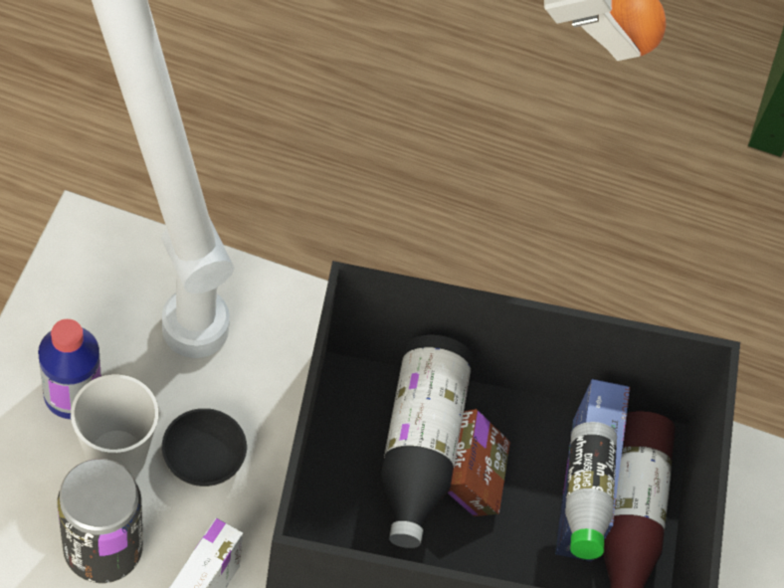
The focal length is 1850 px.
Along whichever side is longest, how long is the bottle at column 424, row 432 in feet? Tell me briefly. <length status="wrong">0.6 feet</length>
About 0.7 feet, I think.
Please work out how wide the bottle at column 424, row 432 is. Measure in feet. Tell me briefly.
About 0.2 feet.
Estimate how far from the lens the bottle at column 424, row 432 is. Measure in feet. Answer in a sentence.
I'd estimate 5.8 feet.
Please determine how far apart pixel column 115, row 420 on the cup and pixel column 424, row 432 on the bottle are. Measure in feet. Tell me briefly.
Roughly 1 foot in a straight line.
